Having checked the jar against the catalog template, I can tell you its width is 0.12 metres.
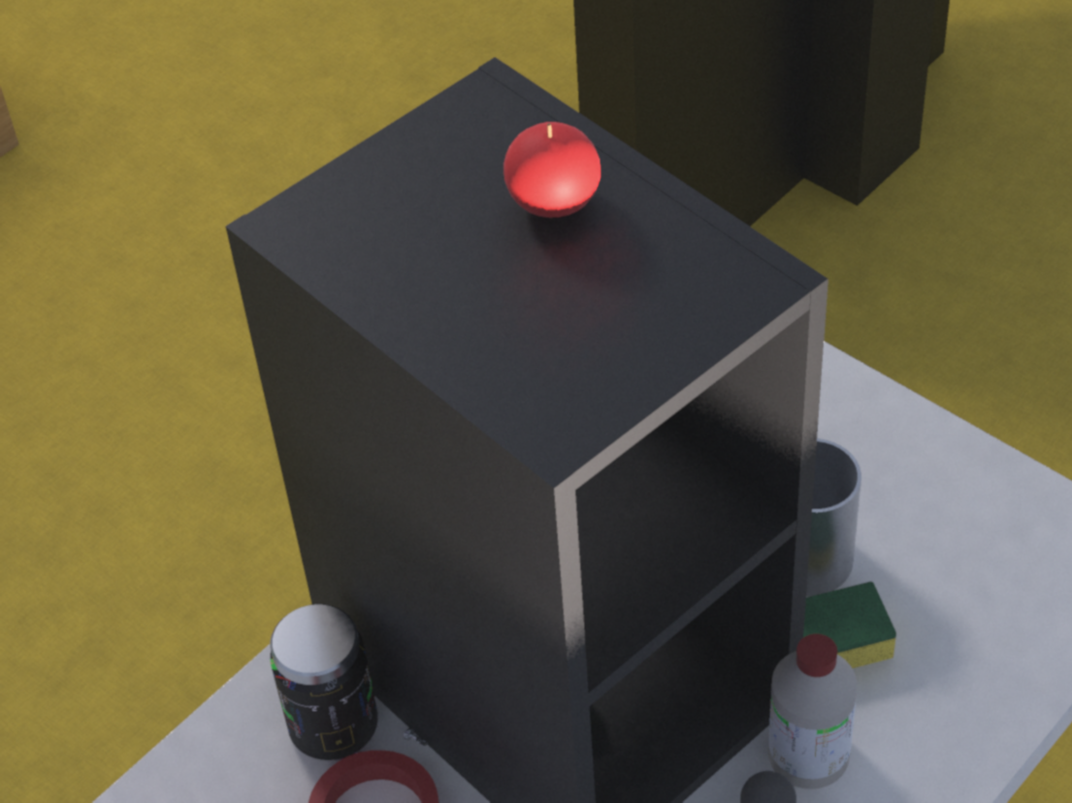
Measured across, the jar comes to 0.12 metres.
